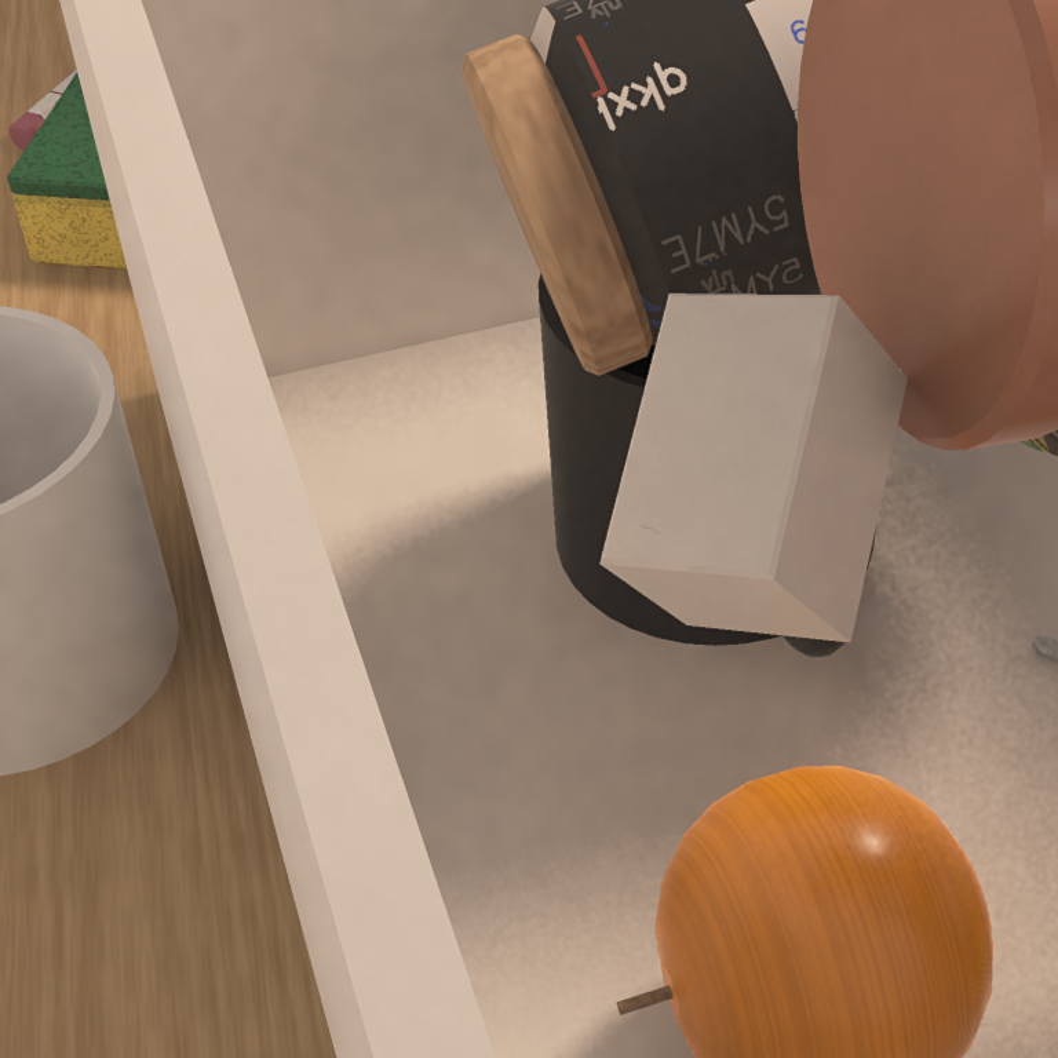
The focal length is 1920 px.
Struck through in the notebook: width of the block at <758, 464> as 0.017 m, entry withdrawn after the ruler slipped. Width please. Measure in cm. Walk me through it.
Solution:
Distance from the camera ≈ 26.2 cm
Opposite edges: (634, 432), (883, 486)
Apparent span = √((883 - 634)² + (486 - 432)²) = 255 px
Actual span = distance from the camera · apparent span / focal length = 26.2 · 255 / 1920 = 3.5 cm
